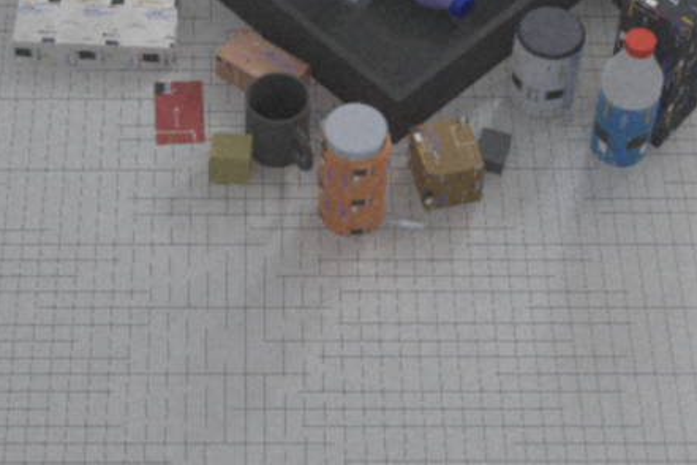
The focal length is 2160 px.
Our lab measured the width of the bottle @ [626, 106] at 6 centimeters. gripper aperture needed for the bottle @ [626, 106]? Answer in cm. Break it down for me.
Actual span ≈ 6.0 cm (from the question)
No estimate is needed, so the answer is 6.0 cm.
